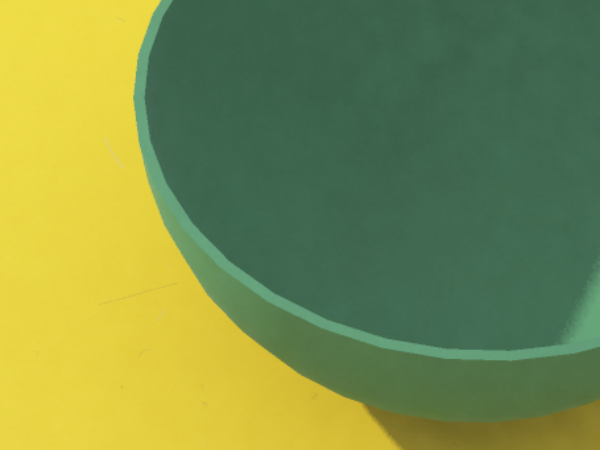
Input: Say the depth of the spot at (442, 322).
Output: Roughly 67.3 cm.
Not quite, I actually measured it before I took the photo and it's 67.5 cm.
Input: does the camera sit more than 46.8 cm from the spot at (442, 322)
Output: yes
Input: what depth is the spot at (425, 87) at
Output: 71.8 cm from the camera.
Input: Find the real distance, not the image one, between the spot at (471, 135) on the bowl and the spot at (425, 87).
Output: It comes to 2 cm.
